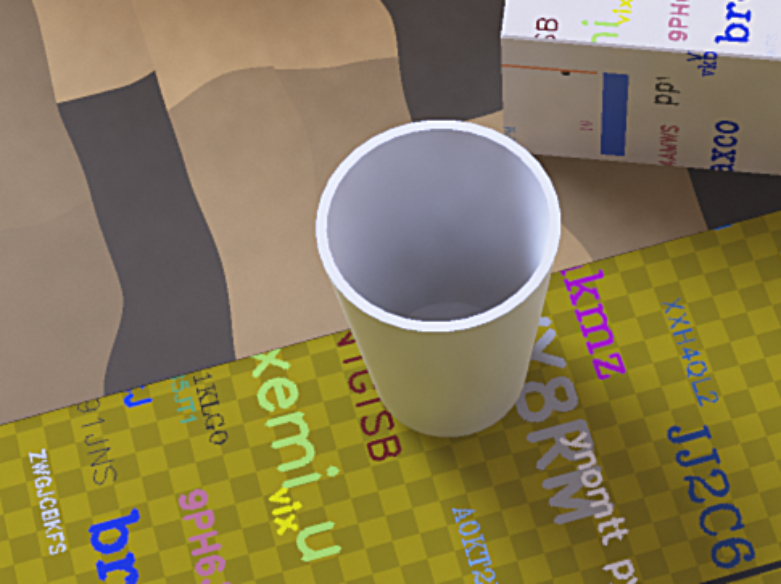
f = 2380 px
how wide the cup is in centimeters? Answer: 6.7
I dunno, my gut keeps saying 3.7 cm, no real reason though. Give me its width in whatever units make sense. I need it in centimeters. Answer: 6.7
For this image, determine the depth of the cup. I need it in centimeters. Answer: 76.8
